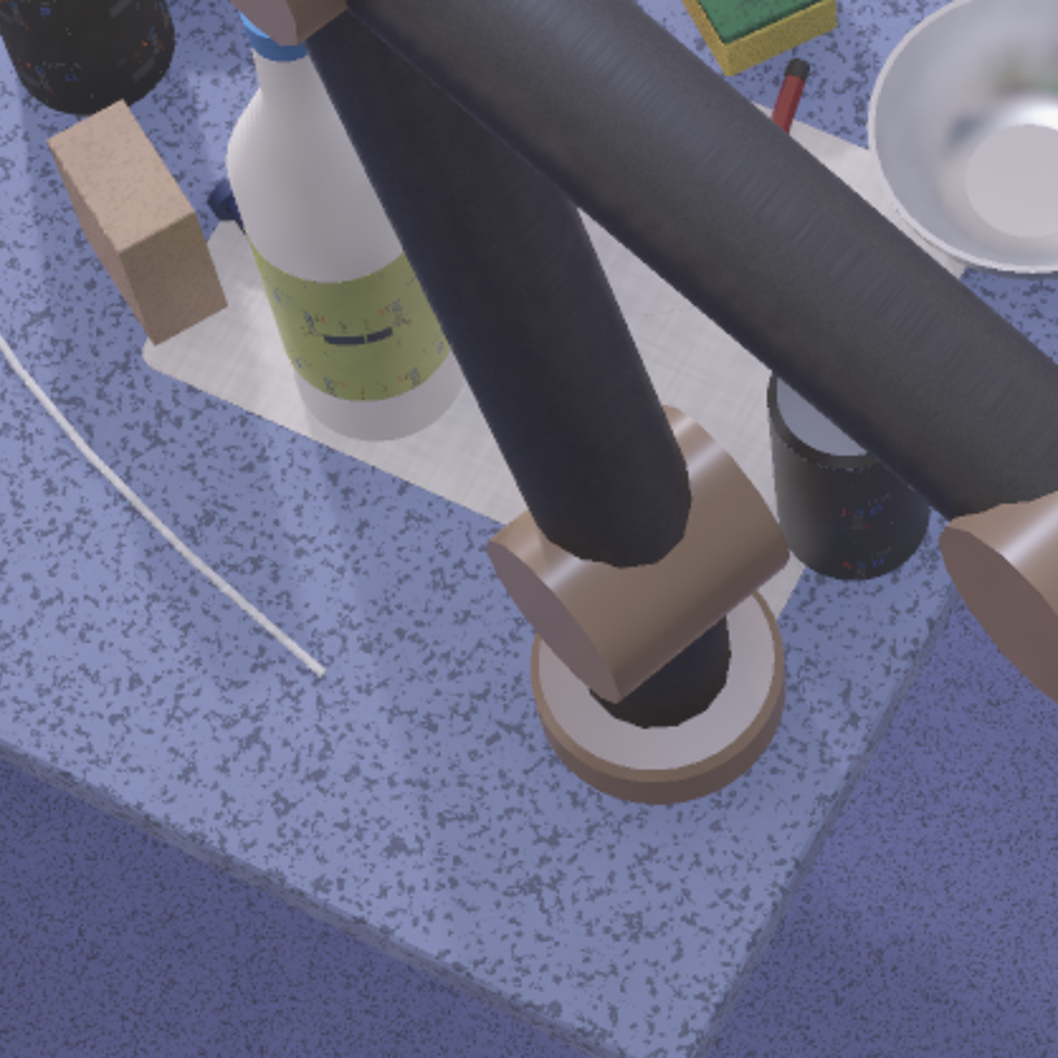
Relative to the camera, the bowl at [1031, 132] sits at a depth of 6 ft.
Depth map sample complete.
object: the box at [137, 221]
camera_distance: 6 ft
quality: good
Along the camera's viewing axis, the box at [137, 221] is 6 ft out.
